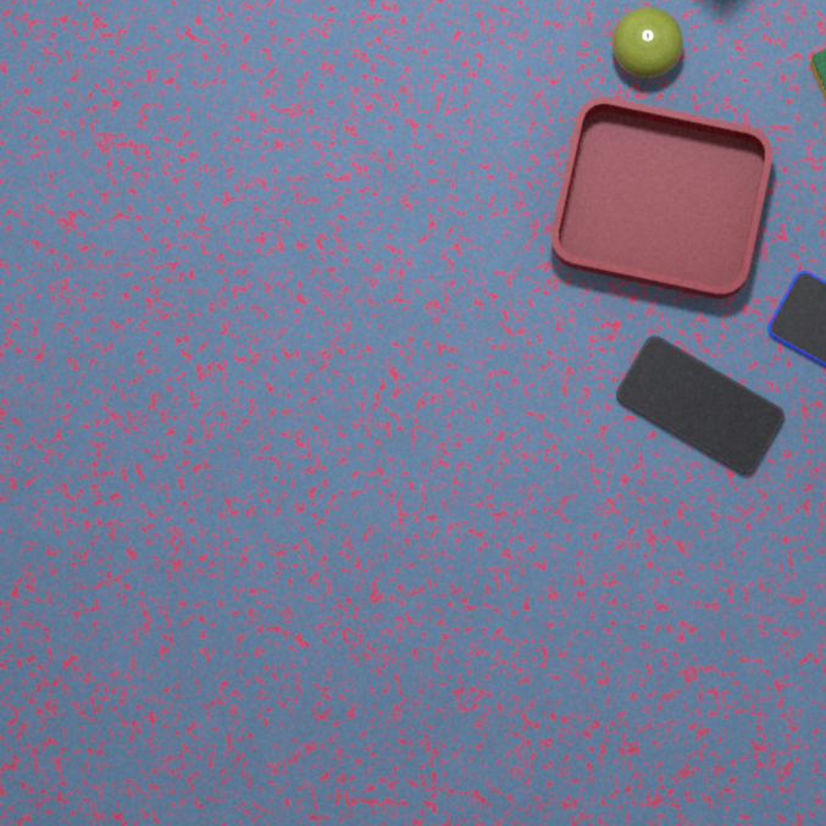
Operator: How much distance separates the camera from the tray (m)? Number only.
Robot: 2.62
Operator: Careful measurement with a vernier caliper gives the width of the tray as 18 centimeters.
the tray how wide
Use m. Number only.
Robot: 0.18
